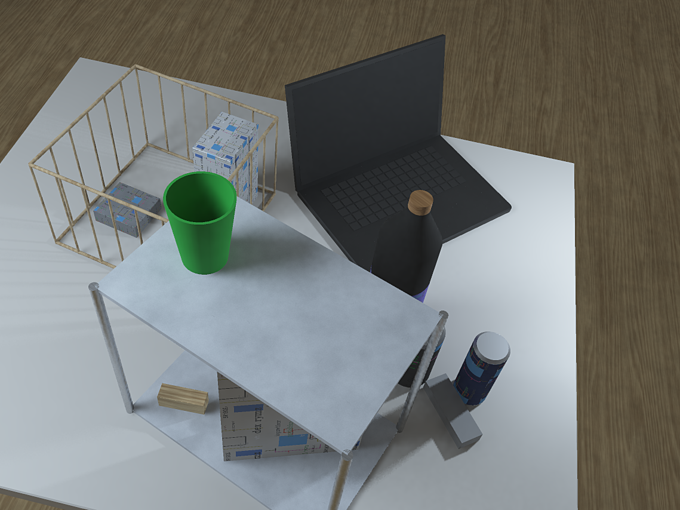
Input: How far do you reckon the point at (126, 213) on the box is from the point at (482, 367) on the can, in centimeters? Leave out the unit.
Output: 64.6
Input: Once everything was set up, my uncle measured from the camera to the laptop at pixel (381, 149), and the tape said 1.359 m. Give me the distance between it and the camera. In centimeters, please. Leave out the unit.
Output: 135.9
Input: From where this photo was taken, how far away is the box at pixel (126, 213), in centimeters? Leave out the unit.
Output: 120
